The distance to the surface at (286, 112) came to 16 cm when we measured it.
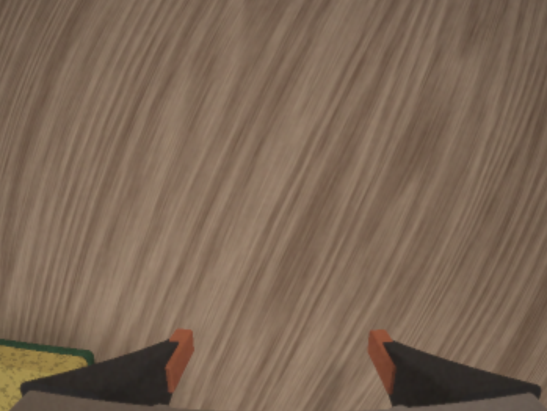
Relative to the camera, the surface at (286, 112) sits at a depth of 16 cm.
